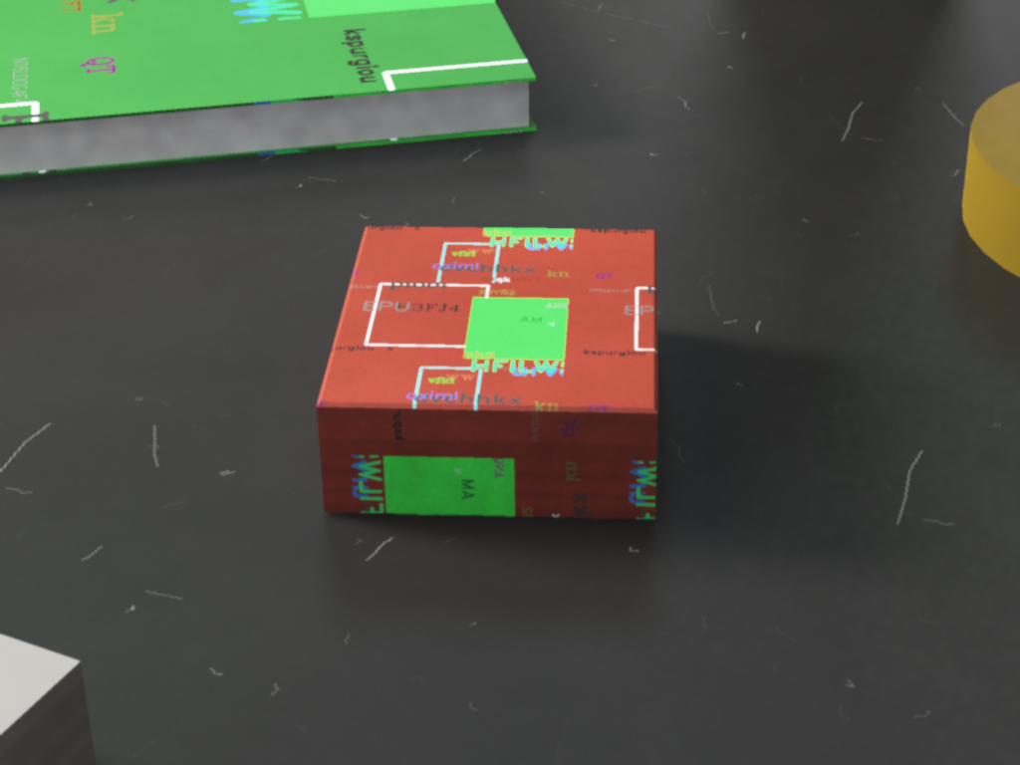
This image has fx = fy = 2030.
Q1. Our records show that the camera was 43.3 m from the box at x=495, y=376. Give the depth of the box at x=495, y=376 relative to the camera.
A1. Roughly 43.3 cm. The 43.3 m figure must have the wrong number or unit.

